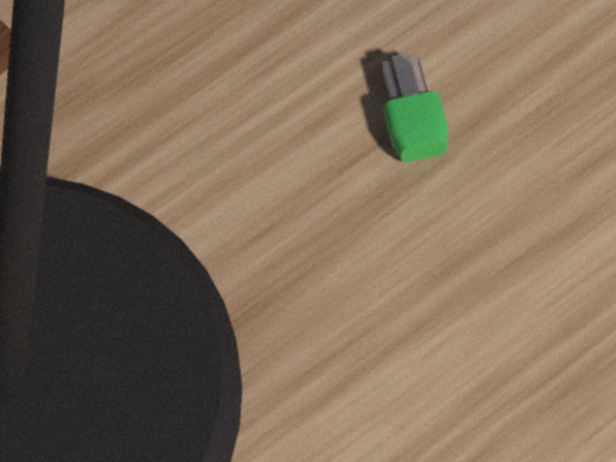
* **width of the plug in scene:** 18 millimeters
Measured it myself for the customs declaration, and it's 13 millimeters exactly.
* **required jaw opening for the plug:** 13 millimeters
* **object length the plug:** 25 millimeters
